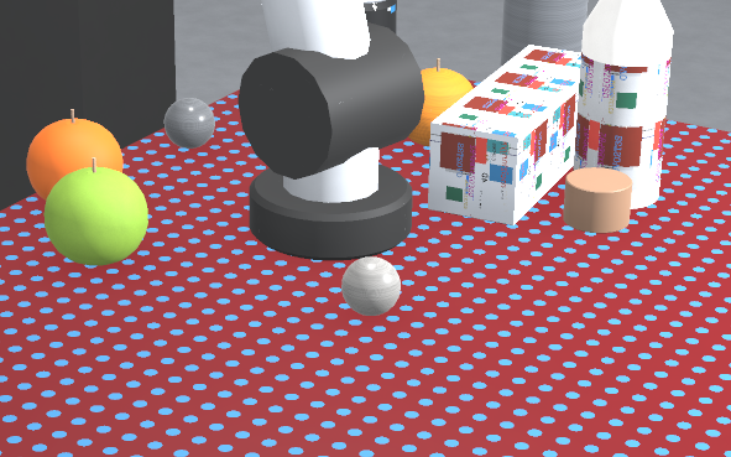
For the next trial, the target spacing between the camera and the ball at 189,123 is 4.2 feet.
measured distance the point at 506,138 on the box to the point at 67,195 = 1 foot
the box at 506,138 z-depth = 4.5 feet
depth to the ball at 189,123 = 4.9 feet
